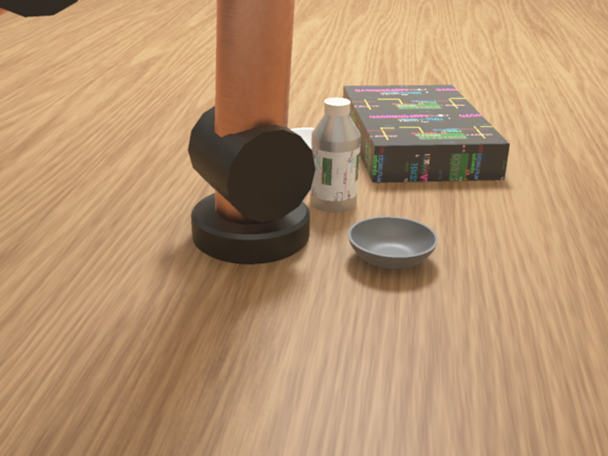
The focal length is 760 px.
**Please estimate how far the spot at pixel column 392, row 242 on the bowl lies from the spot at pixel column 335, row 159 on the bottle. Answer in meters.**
Roughly 0.123 meters

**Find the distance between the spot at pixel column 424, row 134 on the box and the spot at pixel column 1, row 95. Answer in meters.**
Roughly 0.75 meters

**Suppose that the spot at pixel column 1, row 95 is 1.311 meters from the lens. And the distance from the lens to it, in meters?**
1.311 meters

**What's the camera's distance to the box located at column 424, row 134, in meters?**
Roughly 1.015 meters

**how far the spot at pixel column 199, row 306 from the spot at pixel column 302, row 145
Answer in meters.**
Roughly 0.191 meters

